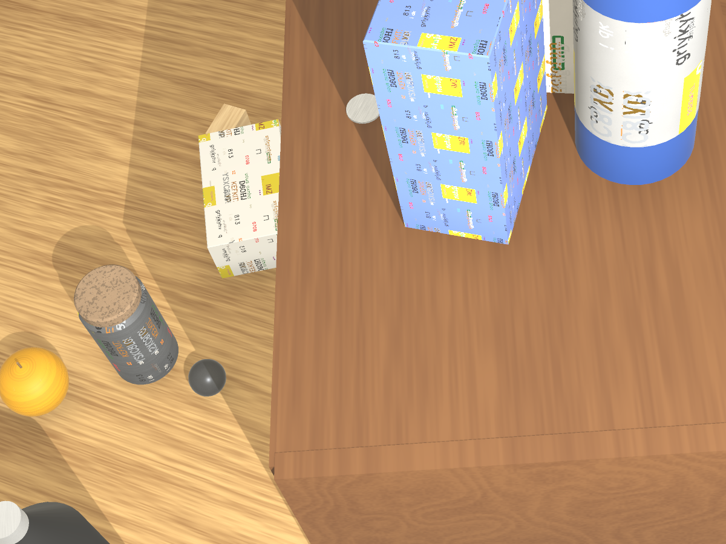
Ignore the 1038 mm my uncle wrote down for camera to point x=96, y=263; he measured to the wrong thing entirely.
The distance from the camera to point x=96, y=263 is 1443 mm.
